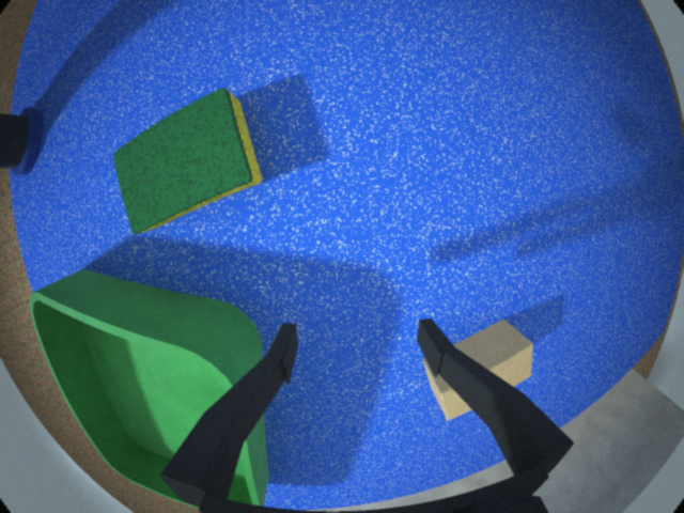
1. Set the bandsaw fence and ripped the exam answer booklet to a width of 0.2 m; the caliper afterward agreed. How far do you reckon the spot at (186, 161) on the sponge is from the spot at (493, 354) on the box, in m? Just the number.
0.272
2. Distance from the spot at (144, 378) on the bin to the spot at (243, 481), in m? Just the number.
0.216
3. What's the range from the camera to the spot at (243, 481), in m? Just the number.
0.264
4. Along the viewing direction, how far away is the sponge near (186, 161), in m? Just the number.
0.139
